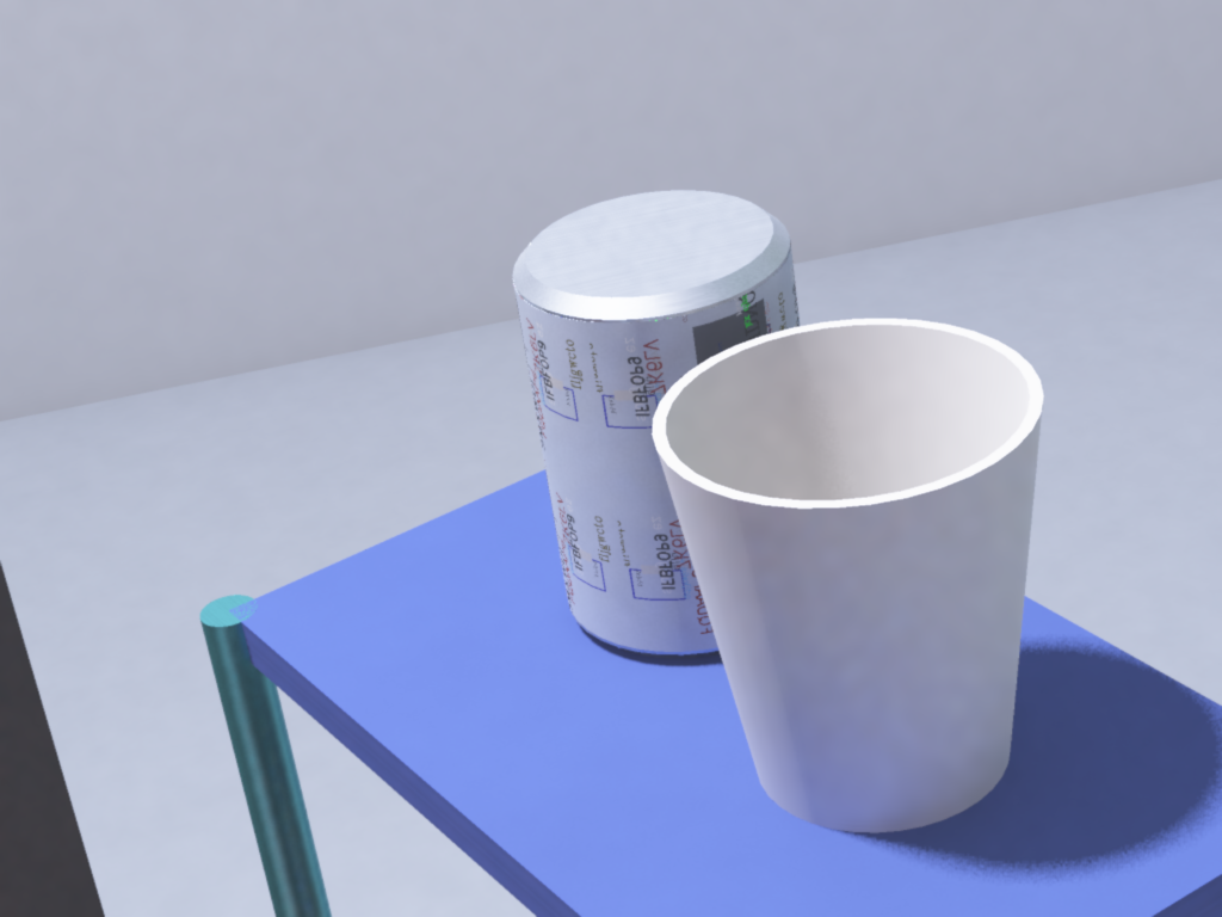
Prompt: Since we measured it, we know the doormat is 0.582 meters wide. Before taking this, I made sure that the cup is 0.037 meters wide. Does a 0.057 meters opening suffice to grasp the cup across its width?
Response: yes

